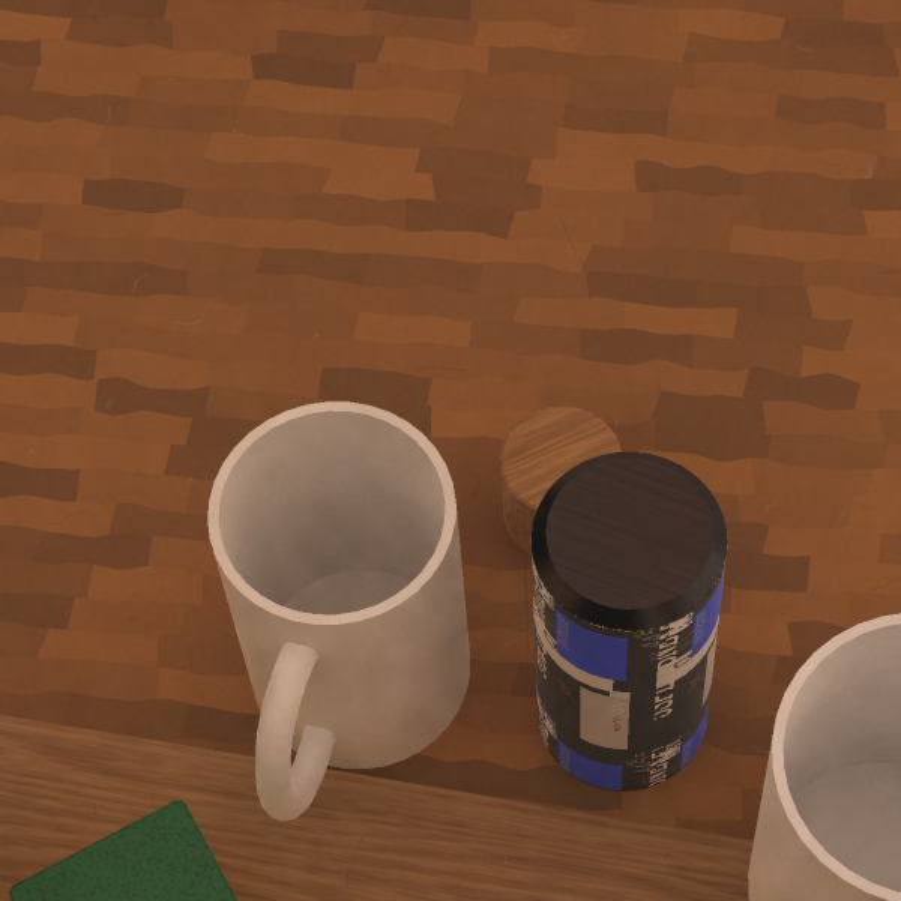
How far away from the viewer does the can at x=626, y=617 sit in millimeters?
713
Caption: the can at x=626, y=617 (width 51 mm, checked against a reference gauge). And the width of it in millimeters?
51
